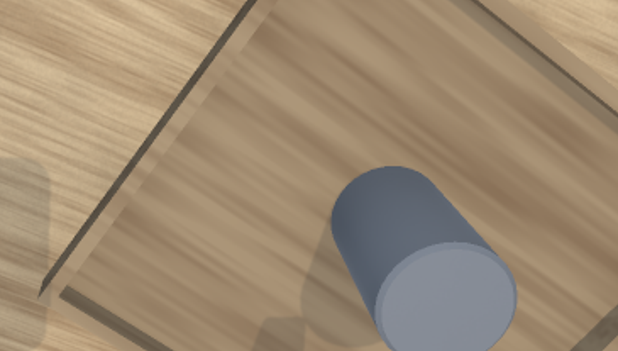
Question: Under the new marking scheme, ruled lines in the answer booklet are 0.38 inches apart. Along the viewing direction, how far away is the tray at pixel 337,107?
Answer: 8 inches.

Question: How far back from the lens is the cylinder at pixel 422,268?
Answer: 7 inches.

